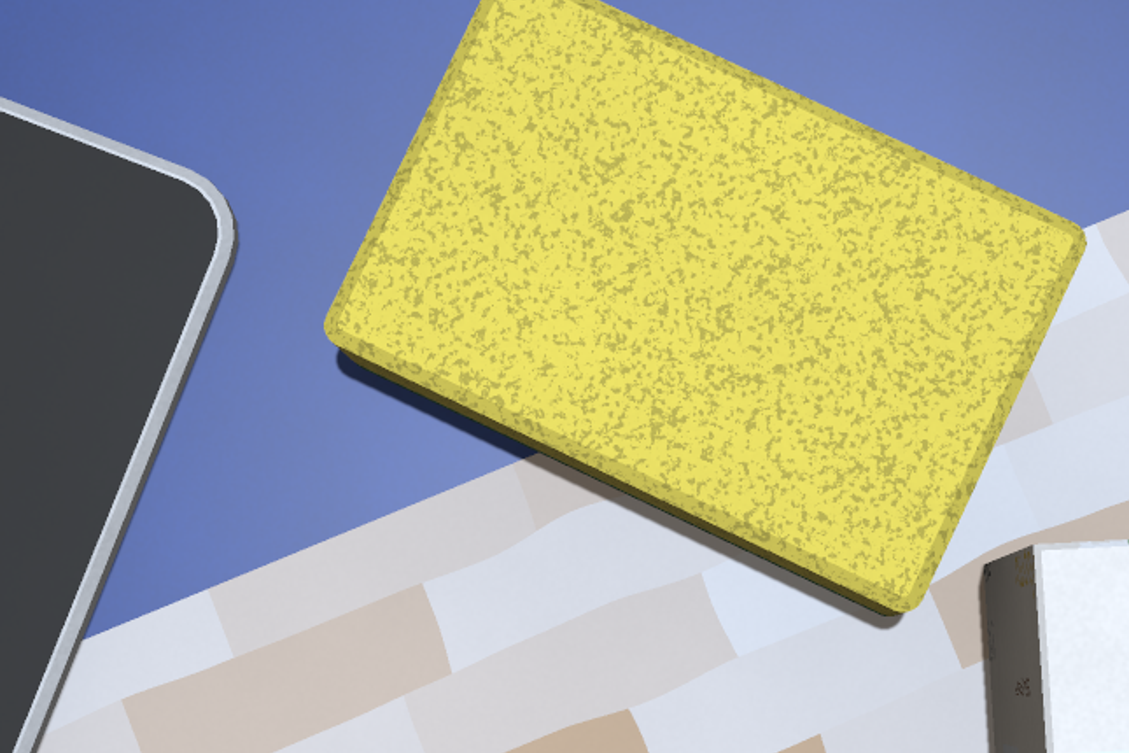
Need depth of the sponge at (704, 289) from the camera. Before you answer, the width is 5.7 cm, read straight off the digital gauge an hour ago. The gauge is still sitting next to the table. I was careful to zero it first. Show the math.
True size ≈ 5.7 cm, as given
Endpoints: (611, 485), (797, 93)
Size in pixels = √((797 − 611)² + (485 − 93)²) = 434 px
Focal length ≈ 3590 px
Distance = focal length × true size / size in pixels = 3590 × 5.7 / 434 = 47.1 cm
